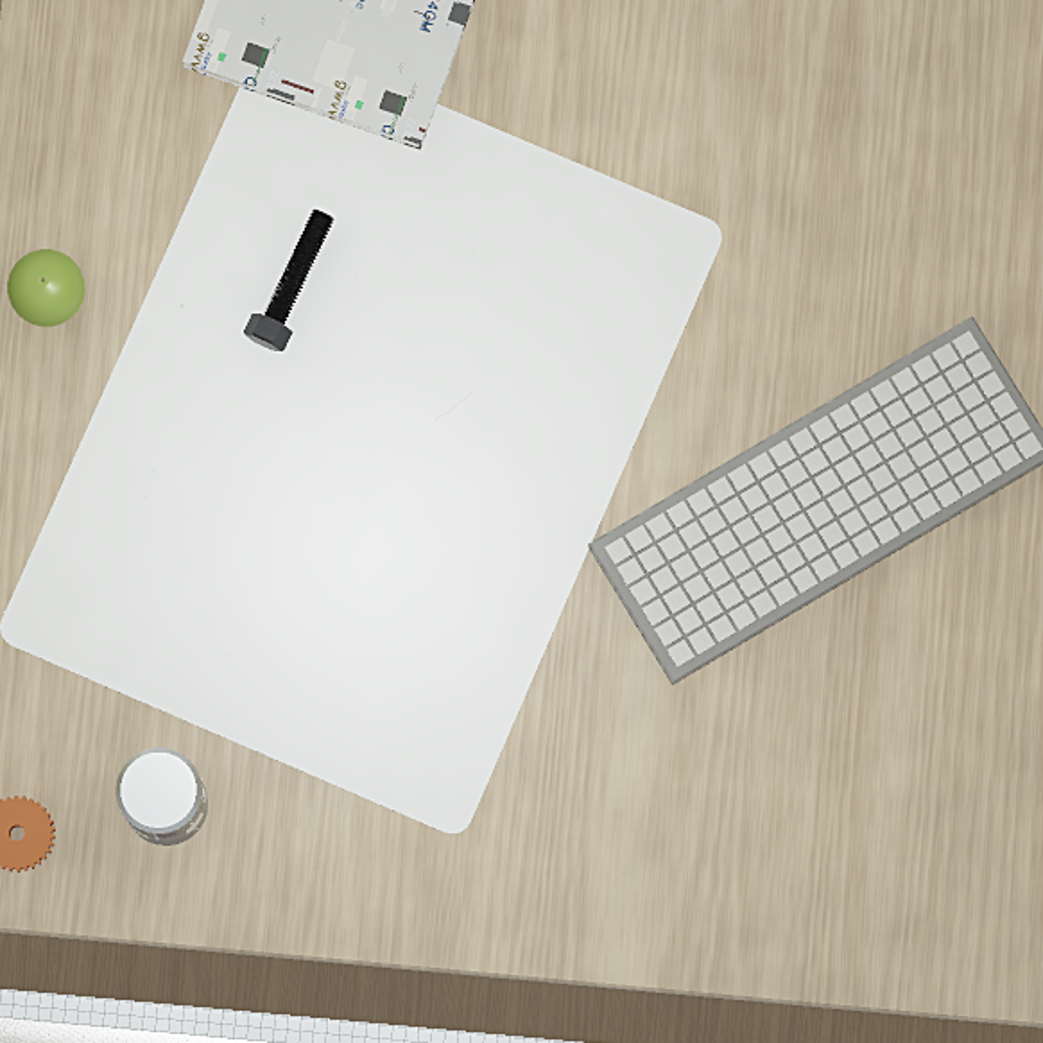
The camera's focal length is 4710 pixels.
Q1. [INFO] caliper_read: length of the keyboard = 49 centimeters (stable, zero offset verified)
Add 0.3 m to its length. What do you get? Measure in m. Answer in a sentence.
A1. That would be 0.79 m.

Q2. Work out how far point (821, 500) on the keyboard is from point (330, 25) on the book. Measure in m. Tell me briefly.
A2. Straight line: 0.75 m.

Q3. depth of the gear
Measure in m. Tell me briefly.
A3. 5.07 m.

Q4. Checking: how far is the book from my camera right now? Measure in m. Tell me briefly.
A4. 5.17 m.

